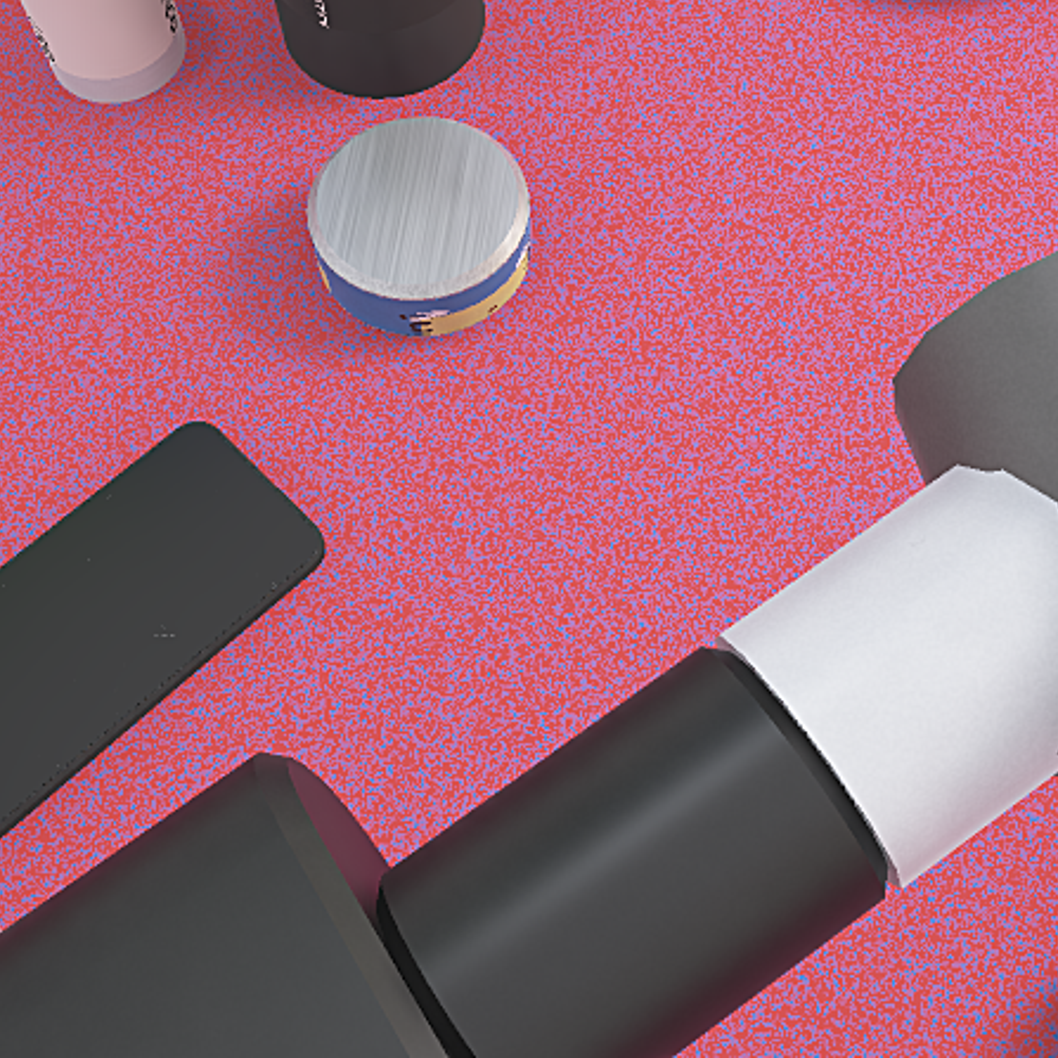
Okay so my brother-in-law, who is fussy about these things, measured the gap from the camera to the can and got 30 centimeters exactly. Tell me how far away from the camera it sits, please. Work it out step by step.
Distance ≈ 30.0 cm (from the question)
There's nothing to calculate: the depth is 30.0 cm.
